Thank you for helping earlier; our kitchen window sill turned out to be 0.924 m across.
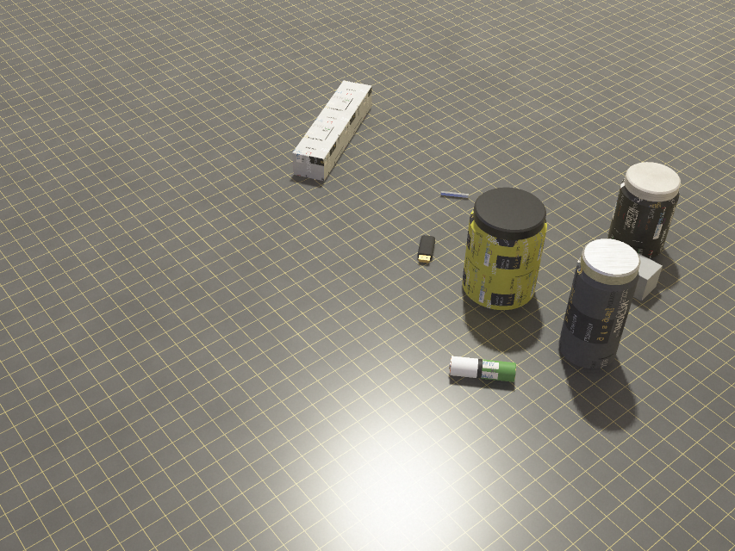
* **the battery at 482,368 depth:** 0.956 m.
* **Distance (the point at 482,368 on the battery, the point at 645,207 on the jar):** 0.293 m.
